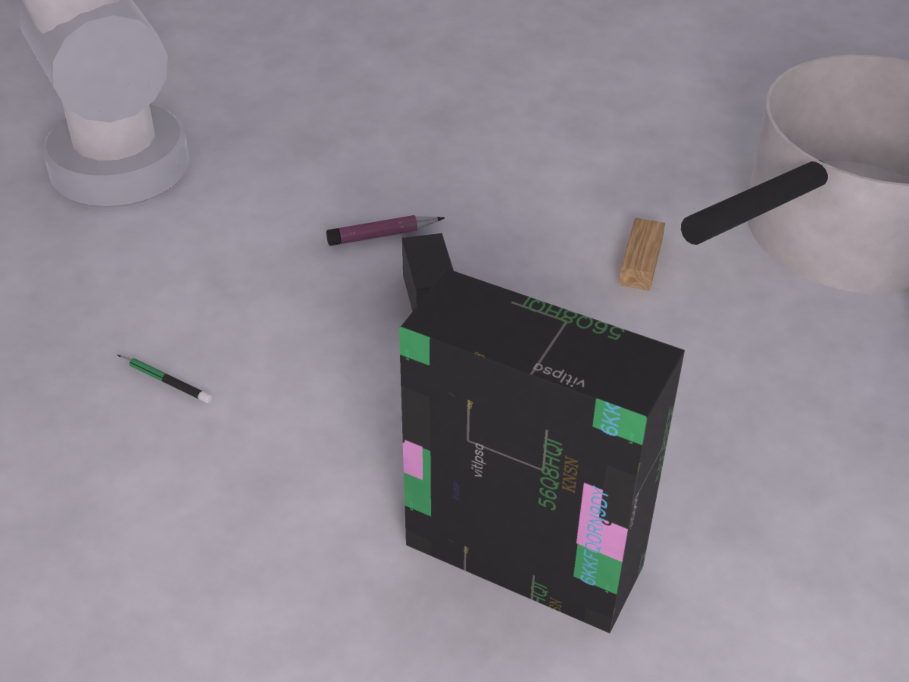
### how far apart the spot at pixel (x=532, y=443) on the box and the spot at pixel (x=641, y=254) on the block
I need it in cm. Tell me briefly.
It comes to 37.7 cm.

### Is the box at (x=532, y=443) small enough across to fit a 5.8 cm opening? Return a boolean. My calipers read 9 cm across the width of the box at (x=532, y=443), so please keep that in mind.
false

